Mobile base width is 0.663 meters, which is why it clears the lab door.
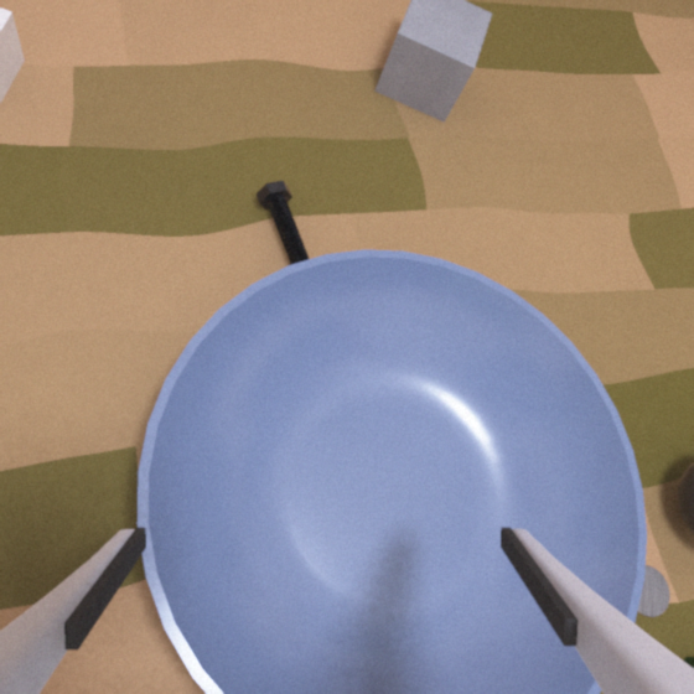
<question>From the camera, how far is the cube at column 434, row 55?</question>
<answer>0.285 meters.</answer>
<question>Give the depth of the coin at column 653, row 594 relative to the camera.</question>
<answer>0.253 meters.</answer>
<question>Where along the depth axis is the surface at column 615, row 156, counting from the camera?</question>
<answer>0.336 meters.</answer>
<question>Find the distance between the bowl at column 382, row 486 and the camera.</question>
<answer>0.241 meters.</answer>
